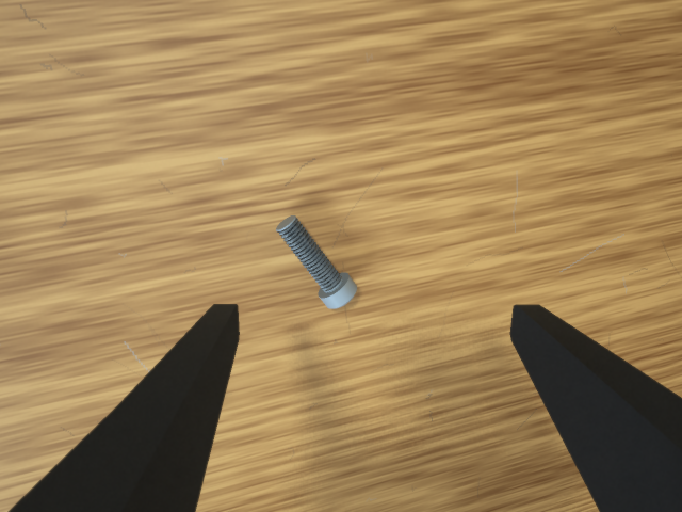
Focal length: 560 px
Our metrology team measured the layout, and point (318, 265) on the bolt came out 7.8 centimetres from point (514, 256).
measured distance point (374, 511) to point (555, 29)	19.1 centimetres
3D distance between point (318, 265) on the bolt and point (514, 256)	7.8 centimetres
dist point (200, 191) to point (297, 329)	5.8 centimetres
